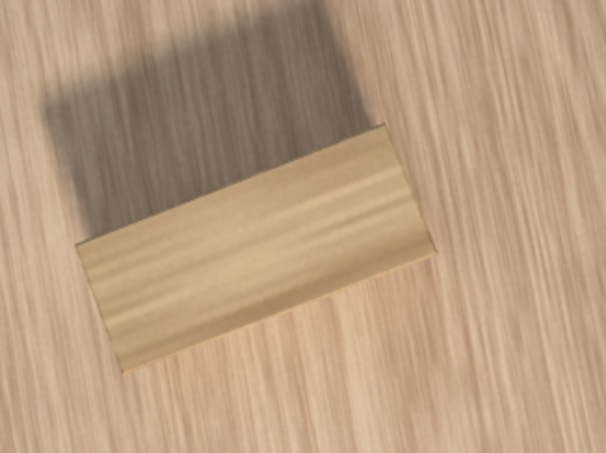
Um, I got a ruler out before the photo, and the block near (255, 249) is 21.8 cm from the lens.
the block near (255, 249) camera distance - 21.8 cm
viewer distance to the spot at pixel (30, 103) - 25.1 cm
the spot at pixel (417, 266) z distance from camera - 24.7 cm
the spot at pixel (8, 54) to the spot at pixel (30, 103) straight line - 1.3 cm
